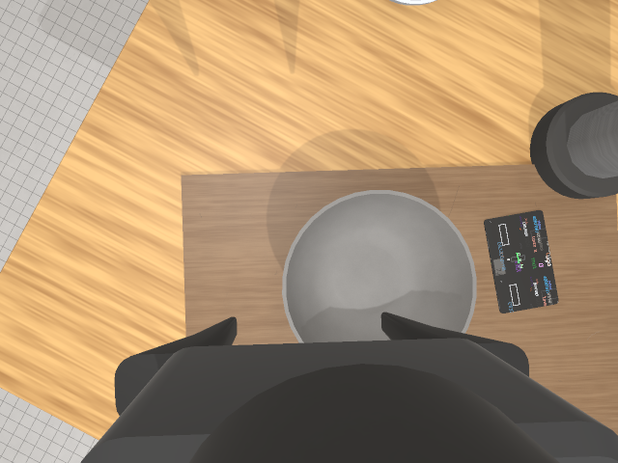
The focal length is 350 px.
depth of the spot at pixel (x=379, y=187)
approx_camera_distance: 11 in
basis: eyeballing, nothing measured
That's 12.4 in.
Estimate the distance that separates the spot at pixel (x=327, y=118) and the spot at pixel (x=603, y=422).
It's about 14.6 in.
